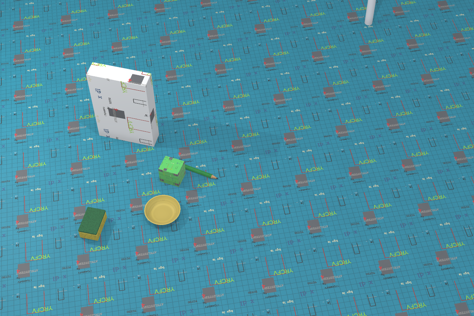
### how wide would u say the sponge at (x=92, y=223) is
0.07 m

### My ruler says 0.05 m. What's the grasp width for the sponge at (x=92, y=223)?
0.05 m

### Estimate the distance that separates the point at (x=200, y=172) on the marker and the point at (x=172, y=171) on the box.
0.08 m

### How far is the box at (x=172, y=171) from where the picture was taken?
1.99 m

